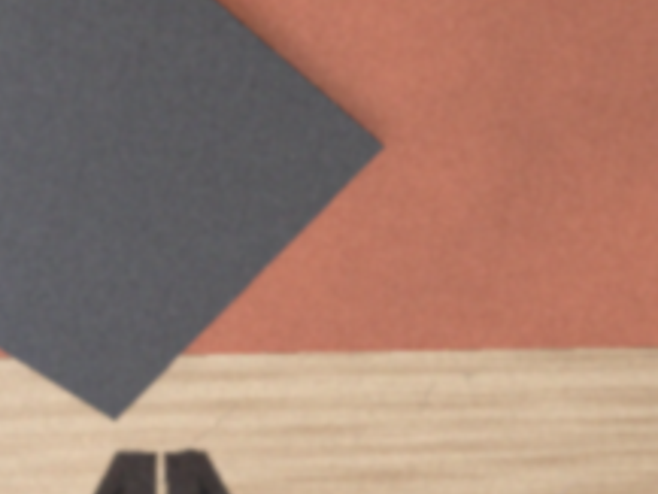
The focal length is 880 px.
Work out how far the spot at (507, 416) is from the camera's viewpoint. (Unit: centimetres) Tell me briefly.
That's 27cm.
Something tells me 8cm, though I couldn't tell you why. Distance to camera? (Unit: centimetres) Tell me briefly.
The depth is 27cm.
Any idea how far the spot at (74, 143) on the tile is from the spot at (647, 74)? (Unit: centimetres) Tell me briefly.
Roughly 14cm in a straight line.
